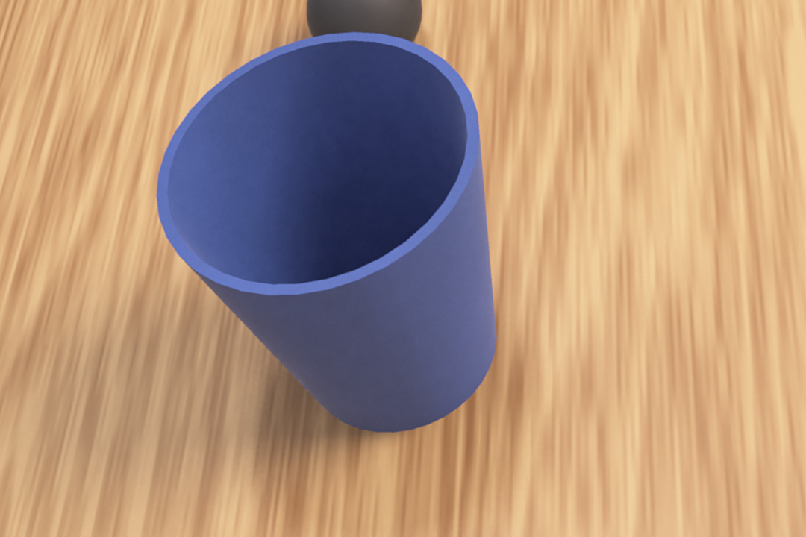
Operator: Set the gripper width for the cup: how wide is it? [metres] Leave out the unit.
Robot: 0.079
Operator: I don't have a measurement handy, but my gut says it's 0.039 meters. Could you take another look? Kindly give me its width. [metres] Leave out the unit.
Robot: 0.079
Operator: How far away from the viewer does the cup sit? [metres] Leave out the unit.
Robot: 0.416
